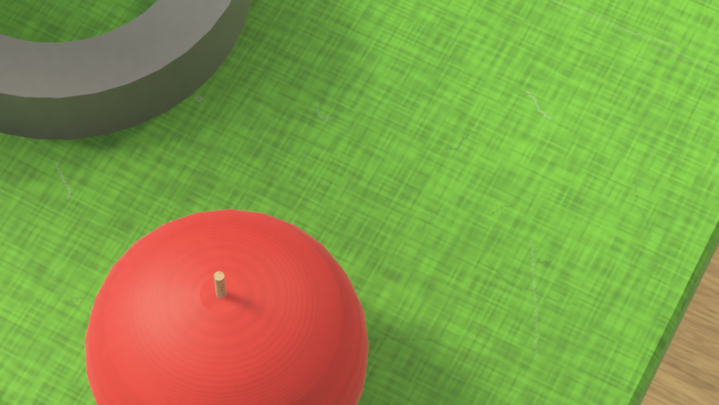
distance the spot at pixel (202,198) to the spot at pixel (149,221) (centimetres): 1.7
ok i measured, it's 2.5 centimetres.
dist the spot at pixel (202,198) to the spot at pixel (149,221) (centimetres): 2.5
